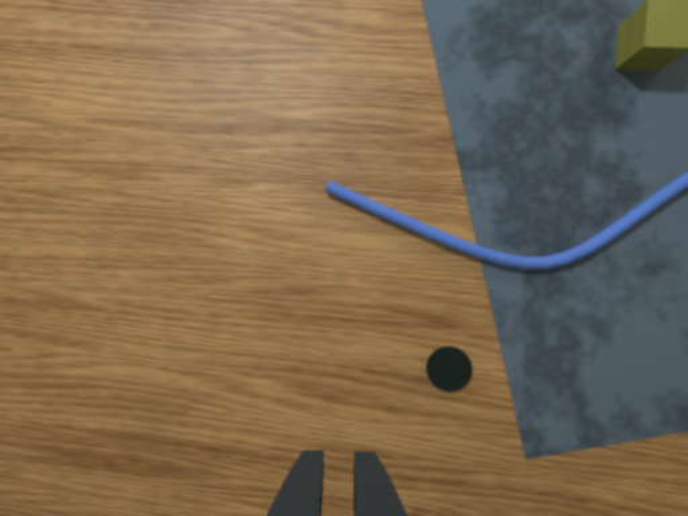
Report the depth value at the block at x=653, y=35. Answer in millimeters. Its depth is about 183 mm.
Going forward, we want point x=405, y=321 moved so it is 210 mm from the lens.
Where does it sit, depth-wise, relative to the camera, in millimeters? Looks like 218 mm.
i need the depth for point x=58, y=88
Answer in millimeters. It's 234 mm away.
